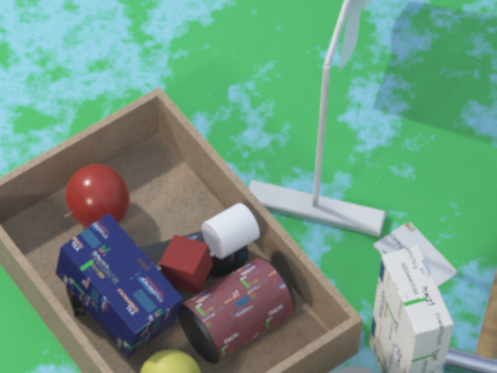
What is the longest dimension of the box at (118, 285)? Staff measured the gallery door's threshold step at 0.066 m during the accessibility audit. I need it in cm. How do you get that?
Distance ≈ 183.4 cm
Opposite edges: (77, 236), (160, 333)
Apparent size = √((160 − 77)² + (333 − 236)²) = 128 px
Focal length ≈ 1710 px
True size = distance × apparent size / focal length = 183.4 × 128 / 1710 = 13.7 cm
